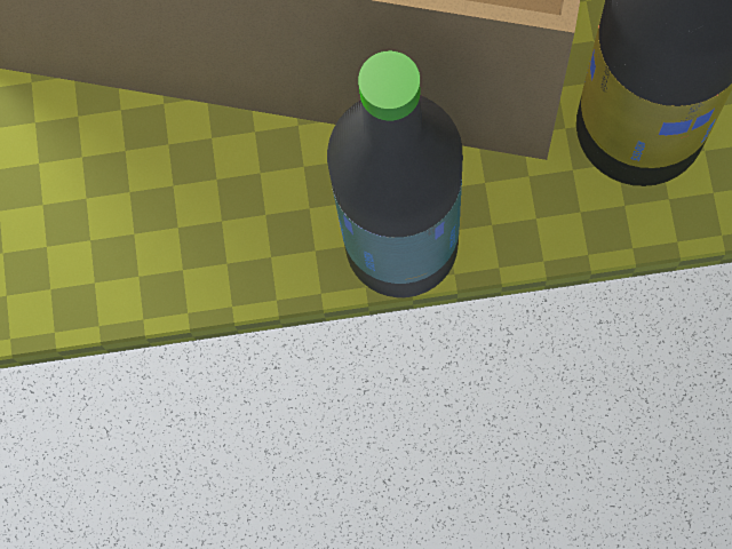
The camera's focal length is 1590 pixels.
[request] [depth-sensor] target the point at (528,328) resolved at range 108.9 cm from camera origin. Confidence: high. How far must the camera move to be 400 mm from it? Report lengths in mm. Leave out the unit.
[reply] 689
